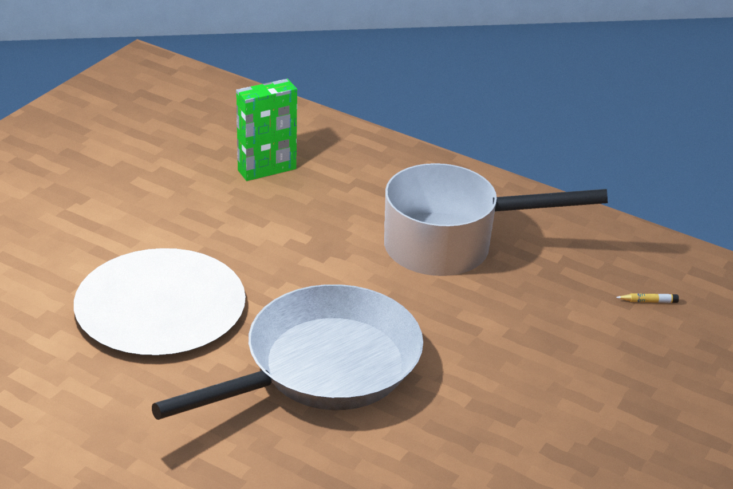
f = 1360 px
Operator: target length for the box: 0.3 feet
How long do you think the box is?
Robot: 0.5 feet.
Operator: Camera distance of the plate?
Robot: 6.5 feet.
